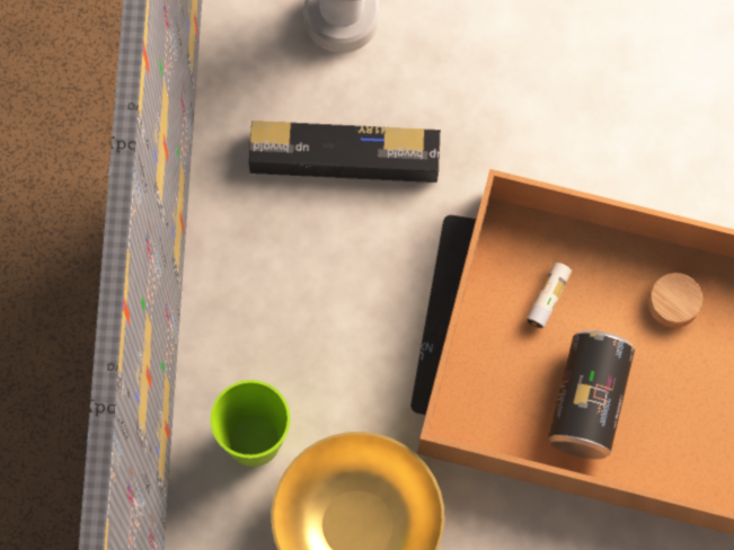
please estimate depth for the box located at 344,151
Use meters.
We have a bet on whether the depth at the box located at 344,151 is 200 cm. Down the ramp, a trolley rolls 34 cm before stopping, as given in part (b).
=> 2.32 m
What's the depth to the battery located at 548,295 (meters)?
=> 2.29 m
